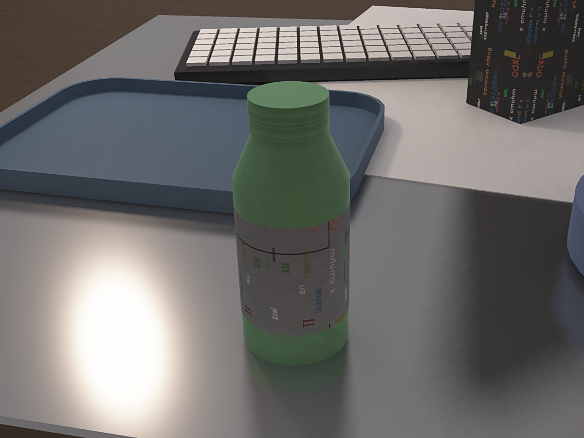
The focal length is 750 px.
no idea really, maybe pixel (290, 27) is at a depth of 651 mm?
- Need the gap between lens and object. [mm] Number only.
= 711
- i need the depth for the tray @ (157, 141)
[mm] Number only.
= 507
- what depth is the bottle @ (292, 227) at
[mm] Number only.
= 272
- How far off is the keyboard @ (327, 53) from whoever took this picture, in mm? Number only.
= 631
